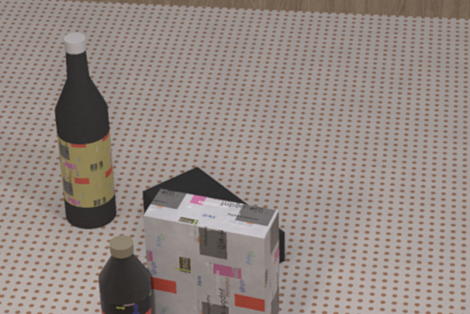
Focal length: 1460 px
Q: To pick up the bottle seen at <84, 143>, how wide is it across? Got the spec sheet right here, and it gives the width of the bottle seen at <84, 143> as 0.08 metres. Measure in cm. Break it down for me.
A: Physical span = 8.0 cm (from the question)
So the width is 8.0 cm.
